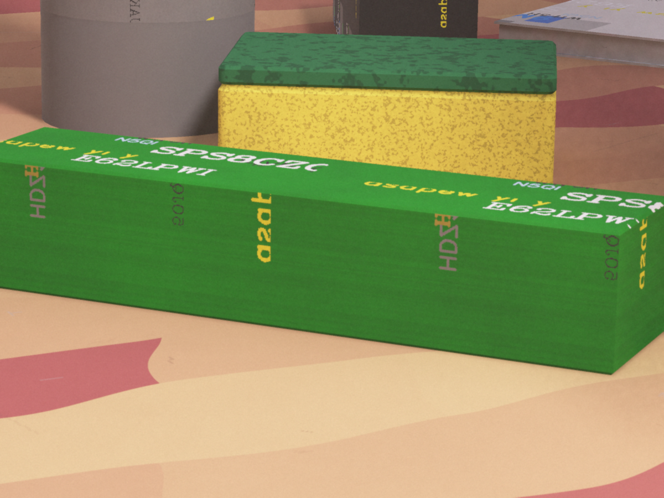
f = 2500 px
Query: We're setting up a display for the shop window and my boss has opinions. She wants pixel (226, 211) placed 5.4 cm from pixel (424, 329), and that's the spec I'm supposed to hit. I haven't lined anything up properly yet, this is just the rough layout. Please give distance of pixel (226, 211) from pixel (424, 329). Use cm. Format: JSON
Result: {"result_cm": 6}
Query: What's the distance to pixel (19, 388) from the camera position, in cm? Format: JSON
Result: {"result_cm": 58.1}
